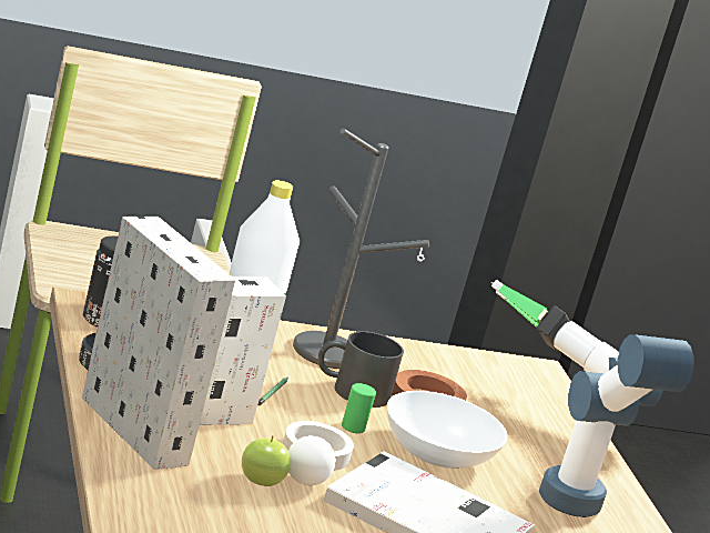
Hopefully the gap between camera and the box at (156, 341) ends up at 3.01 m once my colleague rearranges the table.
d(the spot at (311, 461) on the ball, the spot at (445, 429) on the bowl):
0.34 m
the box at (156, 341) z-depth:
2.52 m
